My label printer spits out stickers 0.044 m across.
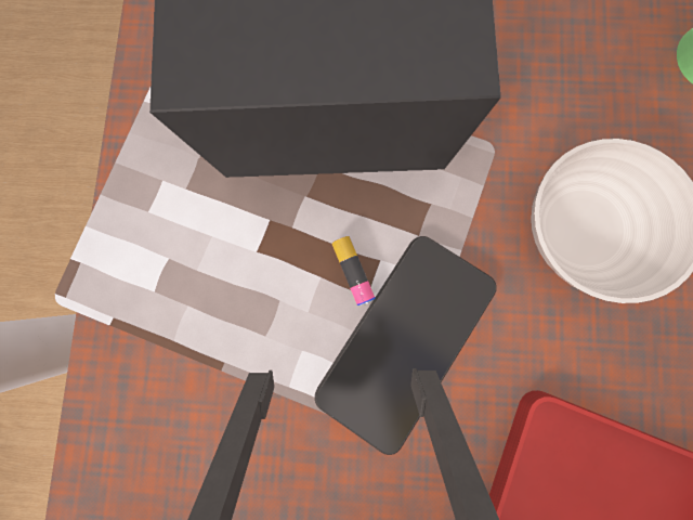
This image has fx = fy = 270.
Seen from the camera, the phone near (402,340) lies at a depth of 0.194 m.
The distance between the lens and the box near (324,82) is 0.134 m.
